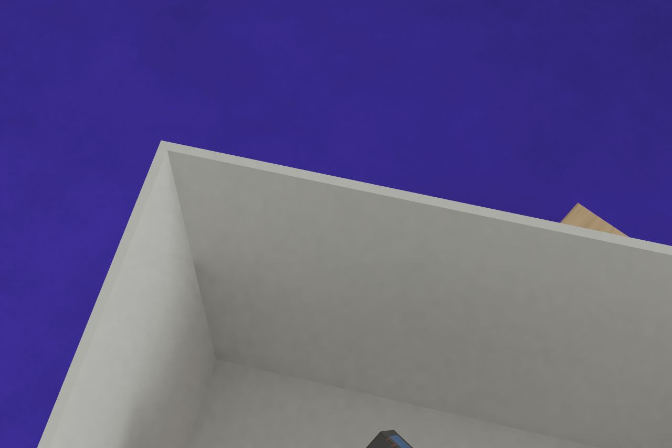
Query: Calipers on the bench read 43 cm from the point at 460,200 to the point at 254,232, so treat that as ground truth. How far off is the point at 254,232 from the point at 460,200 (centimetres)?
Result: It comes to 43 cm.
